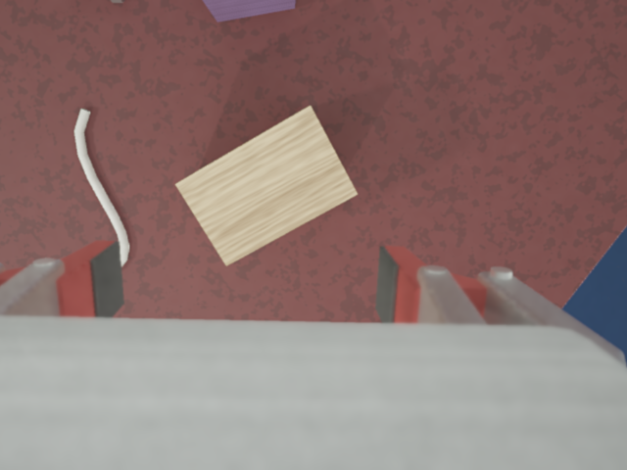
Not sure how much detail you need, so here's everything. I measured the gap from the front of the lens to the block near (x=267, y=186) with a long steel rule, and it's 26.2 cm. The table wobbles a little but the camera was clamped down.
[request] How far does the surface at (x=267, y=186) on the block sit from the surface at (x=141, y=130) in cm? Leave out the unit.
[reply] 12.1
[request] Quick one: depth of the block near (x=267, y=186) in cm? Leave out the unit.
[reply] 26.2
